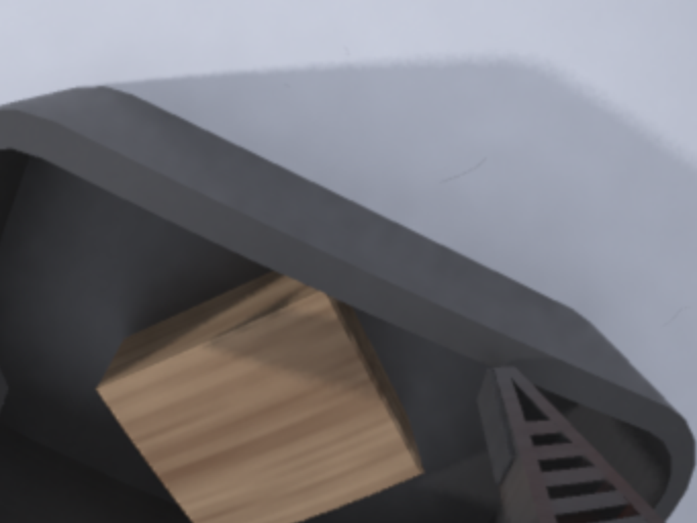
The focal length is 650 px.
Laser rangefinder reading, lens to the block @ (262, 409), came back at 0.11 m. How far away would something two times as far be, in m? 0.22 m
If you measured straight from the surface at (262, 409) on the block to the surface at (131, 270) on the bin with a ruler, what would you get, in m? approximately 0.039 m
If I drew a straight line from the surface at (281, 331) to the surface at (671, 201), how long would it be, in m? approximately 0.089 m
